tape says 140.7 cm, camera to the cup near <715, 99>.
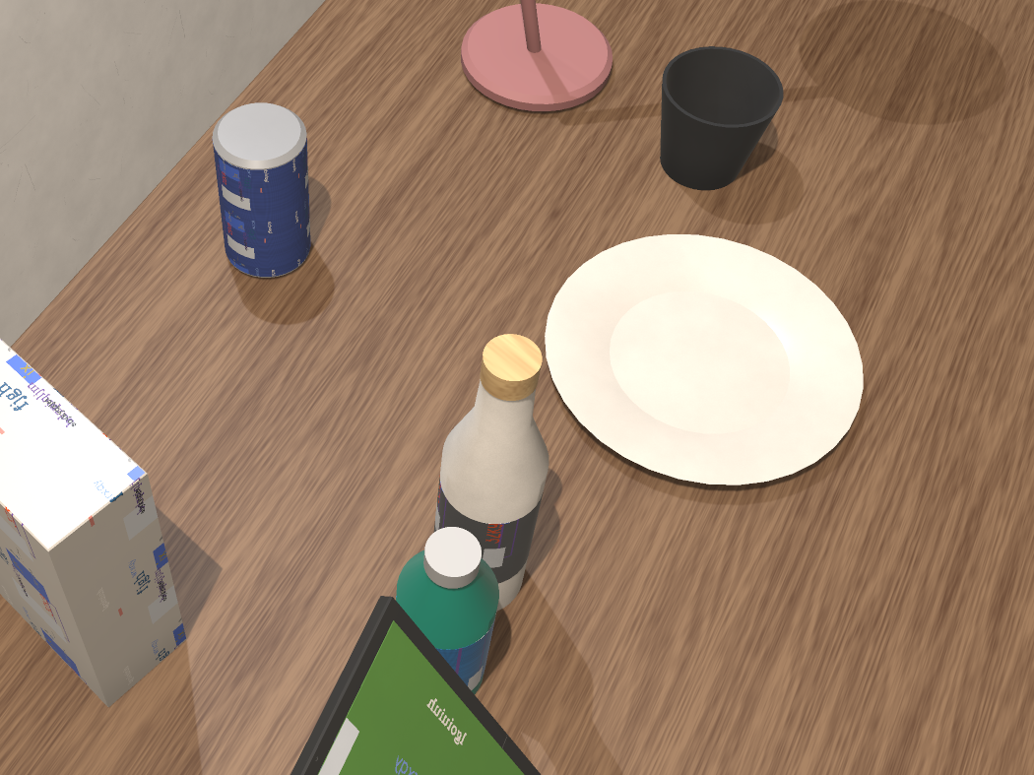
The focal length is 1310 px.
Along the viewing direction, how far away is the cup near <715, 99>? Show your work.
Distance from the camera = 140.7 cm (from the question)
There's nothing to calculate: the depth is 140.7 cm.
